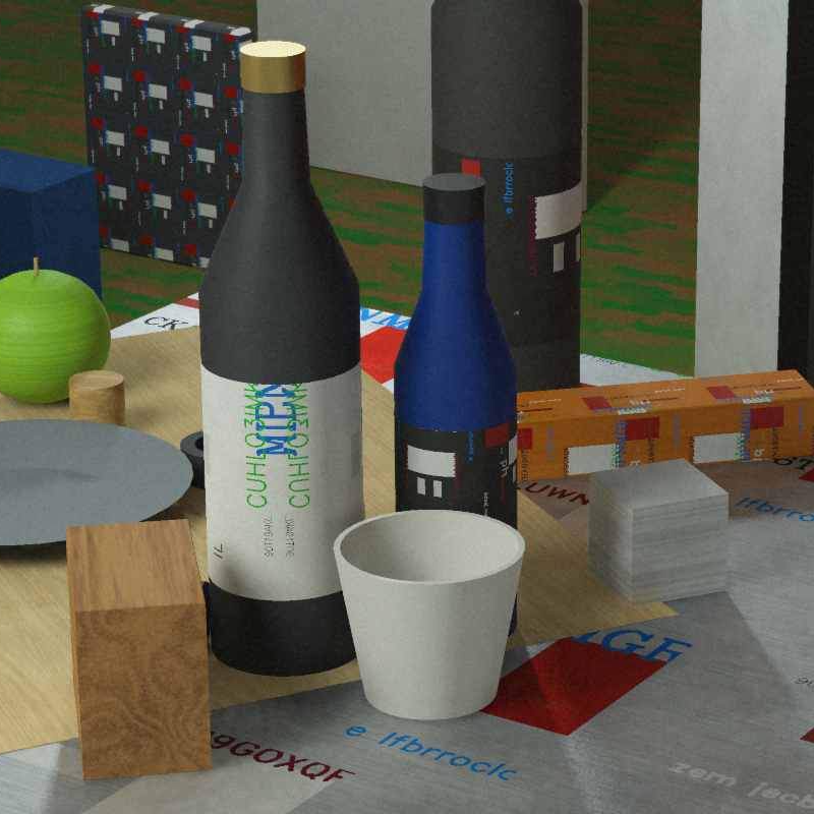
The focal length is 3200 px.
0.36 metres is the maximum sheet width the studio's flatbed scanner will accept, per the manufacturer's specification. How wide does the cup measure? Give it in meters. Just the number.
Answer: 0.08
